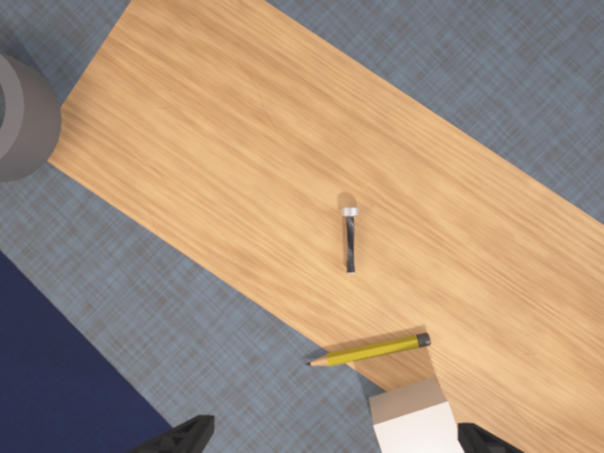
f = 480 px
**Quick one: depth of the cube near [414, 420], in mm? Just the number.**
336

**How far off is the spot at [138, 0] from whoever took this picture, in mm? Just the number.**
412

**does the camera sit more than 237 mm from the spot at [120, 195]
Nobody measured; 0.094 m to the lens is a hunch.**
Yes.

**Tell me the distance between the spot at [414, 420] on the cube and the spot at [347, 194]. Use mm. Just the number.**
179

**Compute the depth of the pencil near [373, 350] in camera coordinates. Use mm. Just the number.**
384

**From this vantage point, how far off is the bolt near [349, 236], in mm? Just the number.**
385

